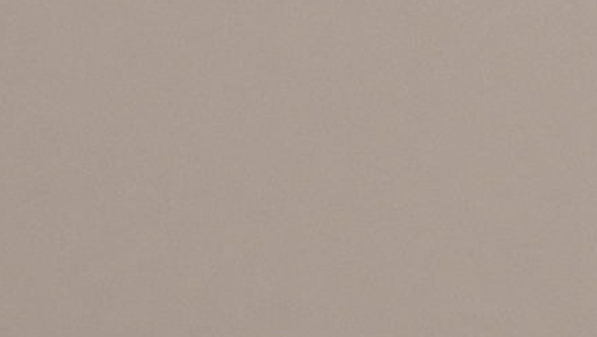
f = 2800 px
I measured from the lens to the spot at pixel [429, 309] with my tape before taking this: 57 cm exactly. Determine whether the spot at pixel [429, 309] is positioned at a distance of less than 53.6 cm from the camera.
No
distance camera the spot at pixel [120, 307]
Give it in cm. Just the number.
52.6
